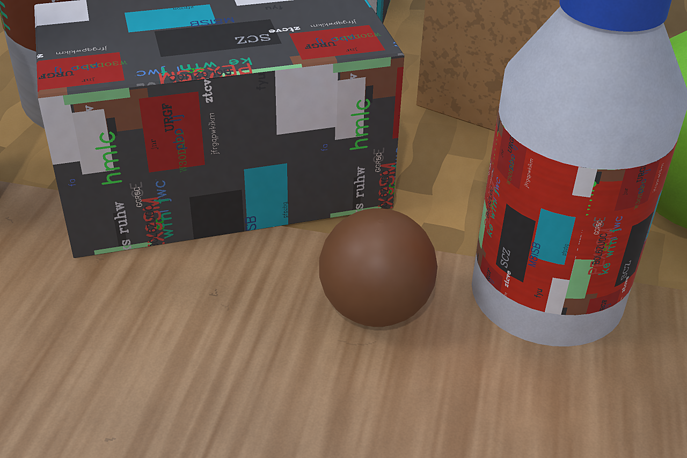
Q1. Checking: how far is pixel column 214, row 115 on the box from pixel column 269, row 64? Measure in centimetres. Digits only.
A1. 2.6

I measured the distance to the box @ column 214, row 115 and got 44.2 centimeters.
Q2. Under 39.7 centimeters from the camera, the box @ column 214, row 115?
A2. Nope.

